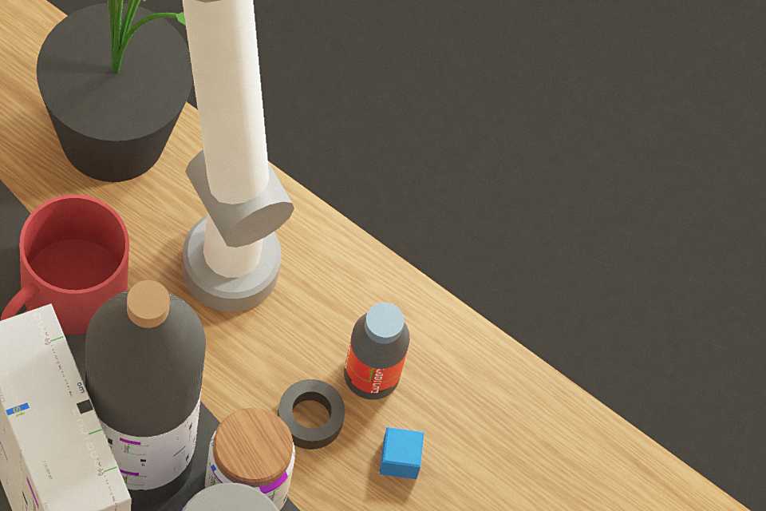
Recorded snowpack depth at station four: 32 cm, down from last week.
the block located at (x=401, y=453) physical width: 3 cm
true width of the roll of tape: 5 cm
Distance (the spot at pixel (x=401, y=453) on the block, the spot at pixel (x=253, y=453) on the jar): 14 cm
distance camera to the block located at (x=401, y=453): 235 cm
